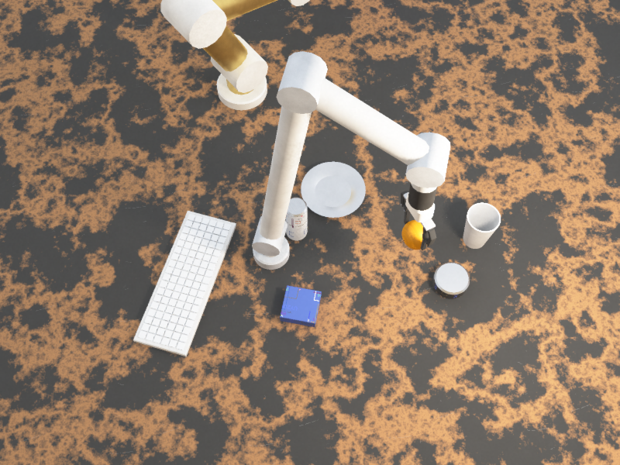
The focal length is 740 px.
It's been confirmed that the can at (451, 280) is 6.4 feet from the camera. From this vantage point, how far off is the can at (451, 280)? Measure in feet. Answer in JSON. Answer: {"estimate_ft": 6.4}
